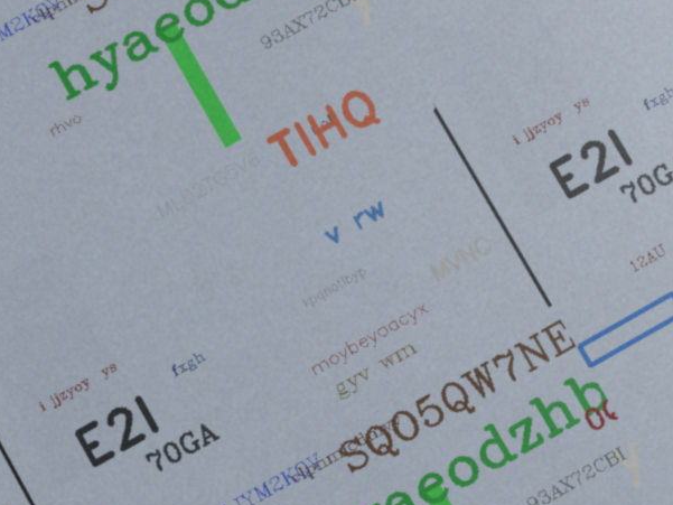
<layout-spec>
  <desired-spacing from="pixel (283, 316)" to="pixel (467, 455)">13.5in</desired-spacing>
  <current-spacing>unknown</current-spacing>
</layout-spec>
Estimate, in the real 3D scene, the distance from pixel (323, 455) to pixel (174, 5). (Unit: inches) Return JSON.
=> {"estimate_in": 2.3}
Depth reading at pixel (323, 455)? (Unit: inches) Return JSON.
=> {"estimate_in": 16.1}
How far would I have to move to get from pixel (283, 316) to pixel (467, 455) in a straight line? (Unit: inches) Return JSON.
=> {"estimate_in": 1.1}
